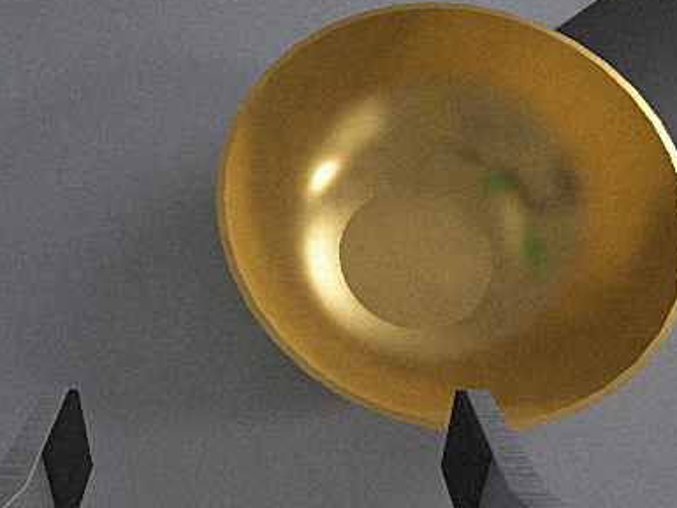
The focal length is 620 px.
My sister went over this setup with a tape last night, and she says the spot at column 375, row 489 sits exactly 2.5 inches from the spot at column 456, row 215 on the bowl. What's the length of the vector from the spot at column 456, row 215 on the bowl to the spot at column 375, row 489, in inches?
From the spot at column 456, row 215 on the bowl to the spot at column 375, row 489 it is 2.5 inches.

